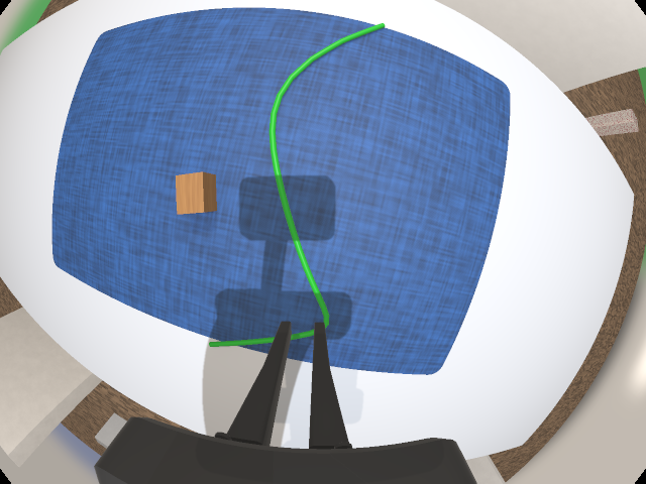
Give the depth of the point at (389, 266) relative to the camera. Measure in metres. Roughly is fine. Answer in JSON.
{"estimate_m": 0.21}
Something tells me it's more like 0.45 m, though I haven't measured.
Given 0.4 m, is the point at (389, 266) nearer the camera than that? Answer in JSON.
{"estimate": true}
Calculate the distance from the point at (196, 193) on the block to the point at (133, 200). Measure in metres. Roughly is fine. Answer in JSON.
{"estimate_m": 0.09}
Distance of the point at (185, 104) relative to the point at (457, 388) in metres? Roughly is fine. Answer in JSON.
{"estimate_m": 0.43}
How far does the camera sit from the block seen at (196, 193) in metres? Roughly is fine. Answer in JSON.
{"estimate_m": 0.17}
